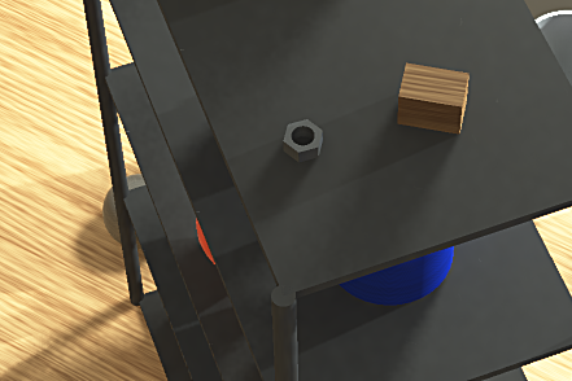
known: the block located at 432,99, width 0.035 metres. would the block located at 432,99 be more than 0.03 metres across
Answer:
Yes
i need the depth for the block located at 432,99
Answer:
The camera depth at the block located at 432,99 is 1.125 metres.
